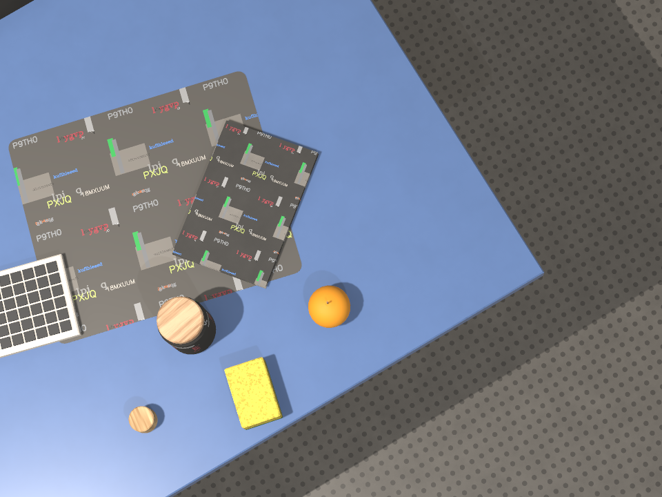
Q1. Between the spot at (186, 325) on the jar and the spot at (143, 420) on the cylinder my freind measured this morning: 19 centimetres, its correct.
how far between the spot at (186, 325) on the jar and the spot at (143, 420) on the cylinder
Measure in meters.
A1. 0.19 metres.

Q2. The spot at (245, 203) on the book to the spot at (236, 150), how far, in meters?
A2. Approximately 0.1 metres.

